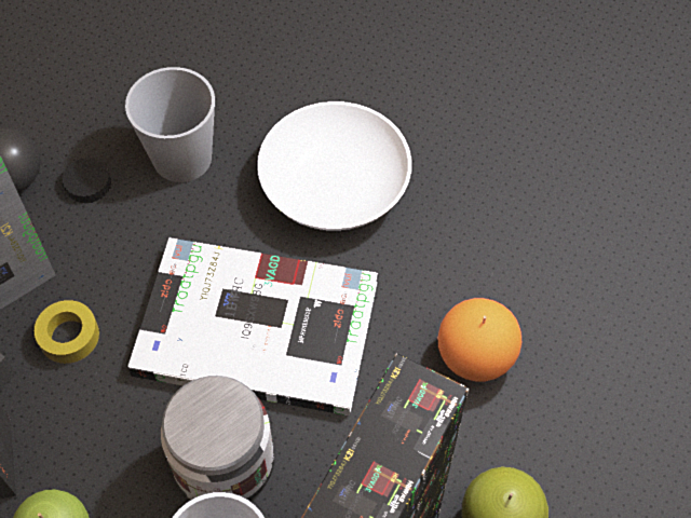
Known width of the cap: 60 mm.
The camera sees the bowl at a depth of 1464 mm.
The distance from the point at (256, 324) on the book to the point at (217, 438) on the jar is 209 mm.
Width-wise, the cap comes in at 60 mm.
